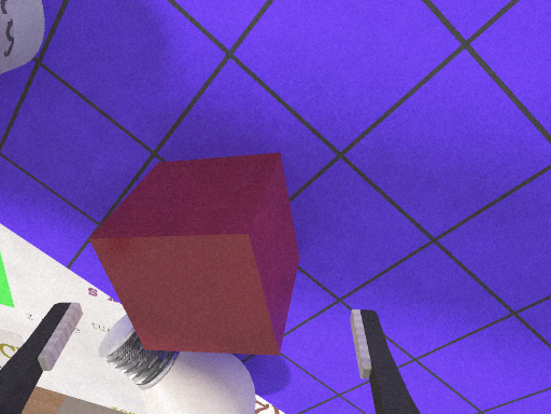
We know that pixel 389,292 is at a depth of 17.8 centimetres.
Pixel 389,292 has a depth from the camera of 17.8 centimetres.
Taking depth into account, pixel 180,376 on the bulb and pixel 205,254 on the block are 9.3 centimetres apart.
